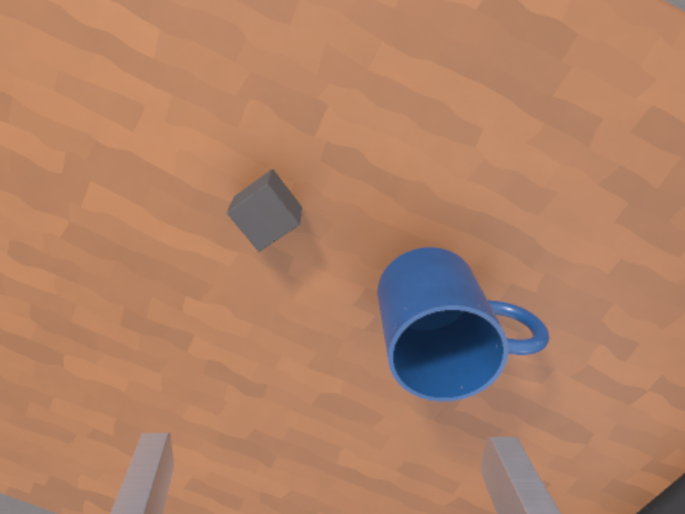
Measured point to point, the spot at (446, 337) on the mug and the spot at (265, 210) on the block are 17.1 cm apart.
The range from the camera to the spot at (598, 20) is 33.4 cm.
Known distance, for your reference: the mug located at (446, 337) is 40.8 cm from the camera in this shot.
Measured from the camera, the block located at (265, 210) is 34.2 cm away.
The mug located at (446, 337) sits 40.8 cm from the camera.
